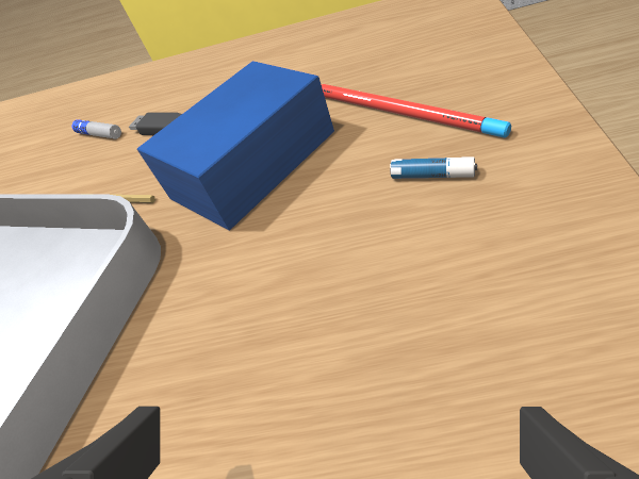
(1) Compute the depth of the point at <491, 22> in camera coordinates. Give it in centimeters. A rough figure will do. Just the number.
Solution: 35
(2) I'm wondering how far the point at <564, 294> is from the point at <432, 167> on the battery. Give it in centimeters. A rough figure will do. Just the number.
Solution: 9
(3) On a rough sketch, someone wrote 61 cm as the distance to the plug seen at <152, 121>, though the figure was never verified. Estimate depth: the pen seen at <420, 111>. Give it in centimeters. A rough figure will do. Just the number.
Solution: 29
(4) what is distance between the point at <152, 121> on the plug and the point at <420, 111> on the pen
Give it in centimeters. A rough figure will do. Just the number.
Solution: 19
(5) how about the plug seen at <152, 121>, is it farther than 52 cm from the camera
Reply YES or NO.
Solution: NO
